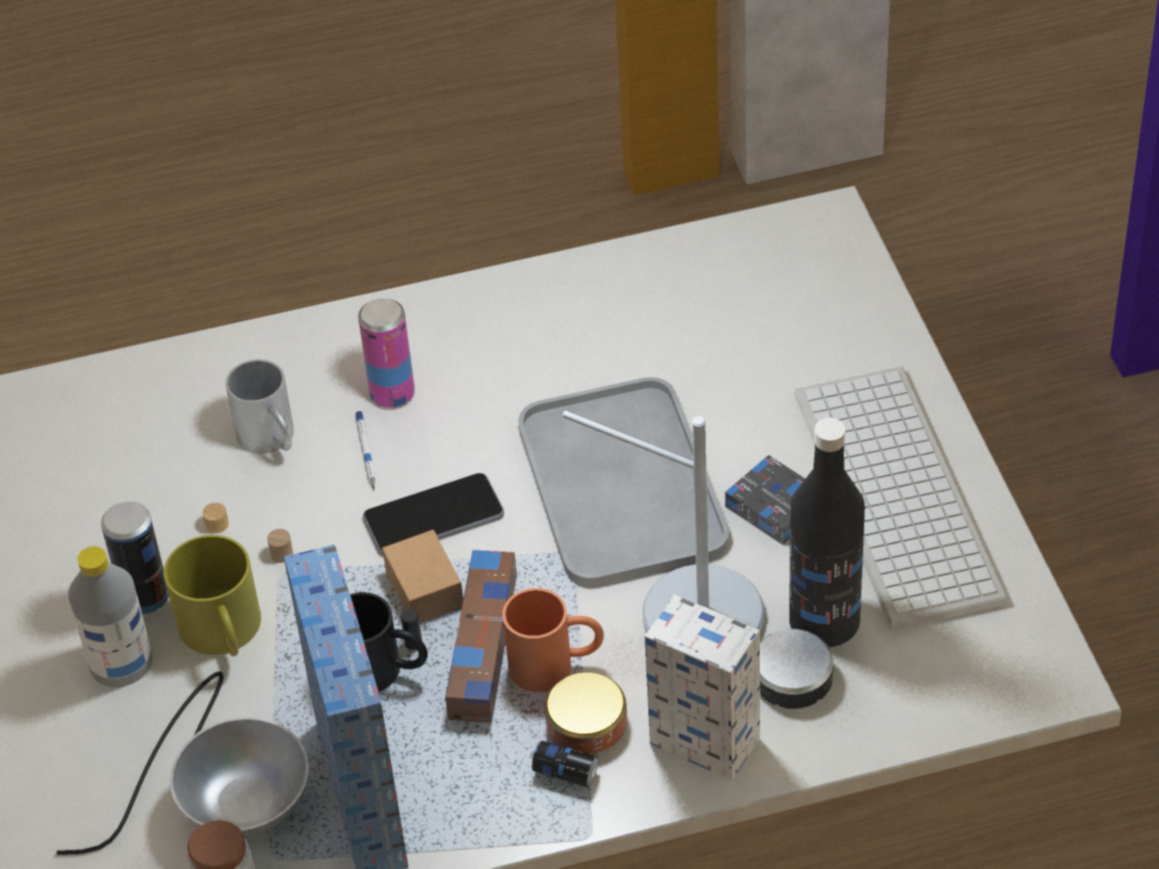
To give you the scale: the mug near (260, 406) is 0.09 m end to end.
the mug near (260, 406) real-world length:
0.09 m
